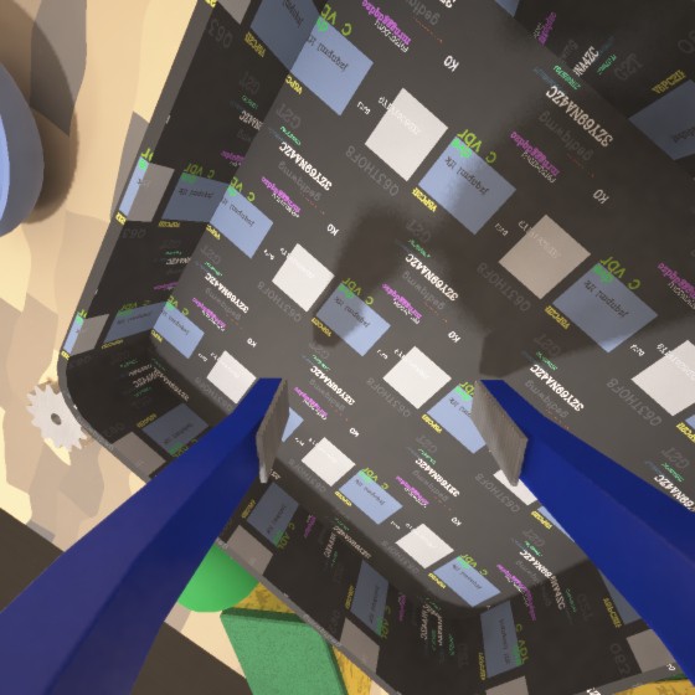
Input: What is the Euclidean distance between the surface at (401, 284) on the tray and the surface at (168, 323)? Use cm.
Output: 12.4 centimeters
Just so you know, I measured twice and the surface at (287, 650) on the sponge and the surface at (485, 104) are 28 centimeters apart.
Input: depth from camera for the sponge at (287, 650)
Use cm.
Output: 19 centimeters
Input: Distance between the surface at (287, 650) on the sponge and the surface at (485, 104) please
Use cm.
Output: 28 centimeters
